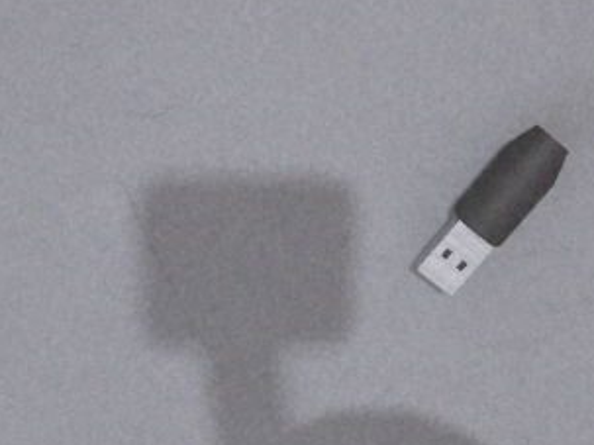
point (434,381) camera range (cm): 18.3
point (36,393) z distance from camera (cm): 18.9
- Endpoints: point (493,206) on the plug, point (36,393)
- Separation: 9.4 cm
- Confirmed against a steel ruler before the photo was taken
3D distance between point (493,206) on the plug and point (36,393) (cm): 9.4
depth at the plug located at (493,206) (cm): 16.1
